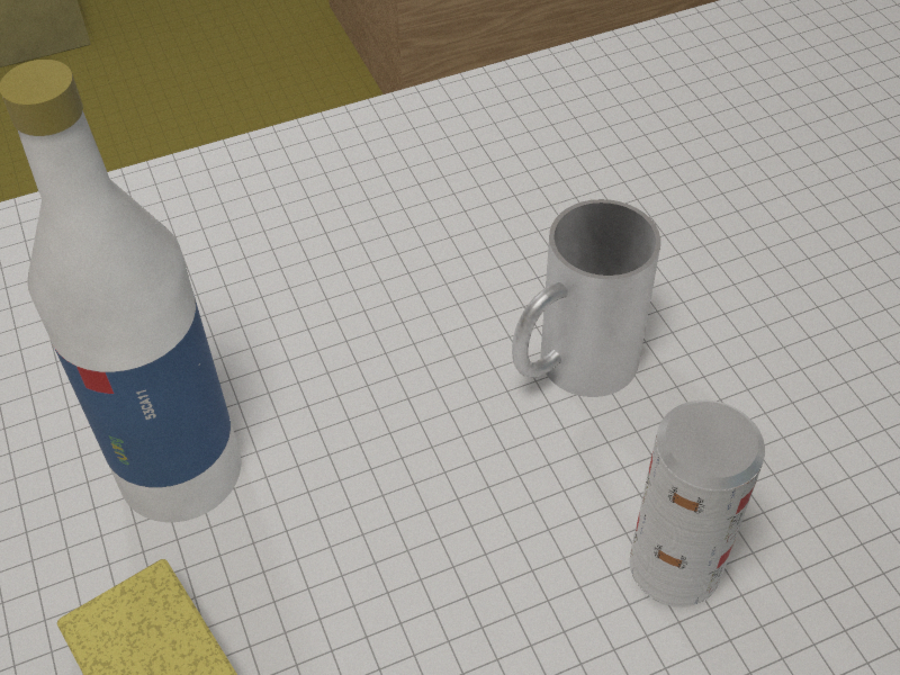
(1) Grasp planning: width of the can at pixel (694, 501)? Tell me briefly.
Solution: Maybe 2 inches.
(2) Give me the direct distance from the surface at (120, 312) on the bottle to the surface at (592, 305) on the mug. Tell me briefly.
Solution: Estimated: 10.8 inches.
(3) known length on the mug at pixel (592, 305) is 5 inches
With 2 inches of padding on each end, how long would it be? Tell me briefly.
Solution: It works out to 9 inches.
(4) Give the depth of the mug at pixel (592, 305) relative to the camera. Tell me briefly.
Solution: 26.1 inches from the camera.
